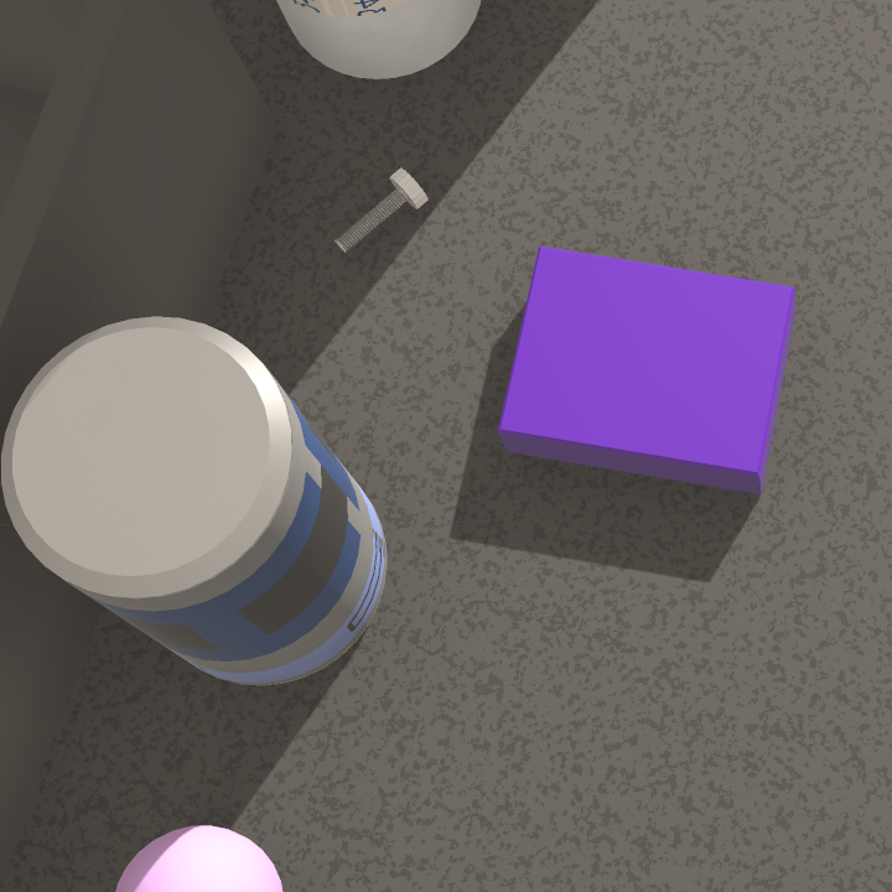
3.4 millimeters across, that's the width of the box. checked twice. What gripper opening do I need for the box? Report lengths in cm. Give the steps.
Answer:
3.4 millimeters can't be right, so I'll go by the picture.
Depth ≈ 60.5 cm
Endpoints: (517, 347), (779, 391)
Size in pixels = sqrt((779 - 517)^2 + (391 - 347)^2) = 266 px
Focal length ≈ 2220 px
Real size = depth * size in pixels / focal length = 60.5 * 266 / 2220 = 7.2 cm
